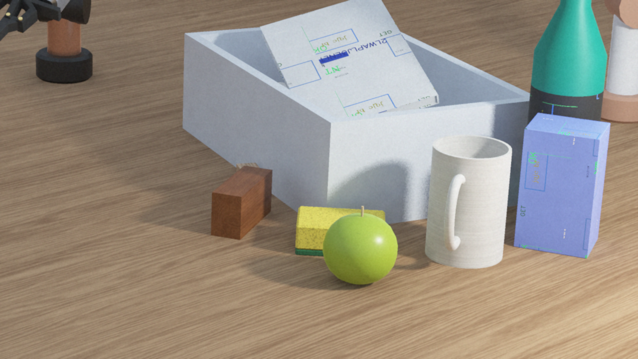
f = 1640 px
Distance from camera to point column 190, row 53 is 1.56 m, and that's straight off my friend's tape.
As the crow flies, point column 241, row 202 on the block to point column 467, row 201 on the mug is 0.18 m.
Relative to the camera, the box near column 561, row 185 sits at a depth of 1.31 m.
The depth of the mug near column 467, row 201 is 1.27 m.
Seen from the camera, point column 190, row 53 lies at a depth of 1.56 m.
